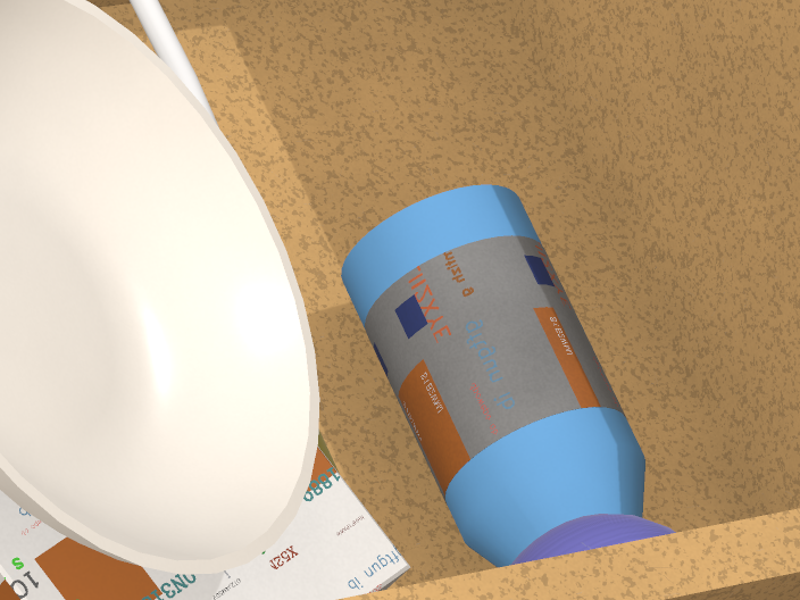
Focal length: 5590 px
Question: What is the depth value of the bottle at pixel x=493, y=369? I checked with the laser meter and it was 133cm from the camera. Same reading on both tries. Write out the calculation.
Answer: Depth = 133.0 cm (from the question)
Answer: 133.0 cm
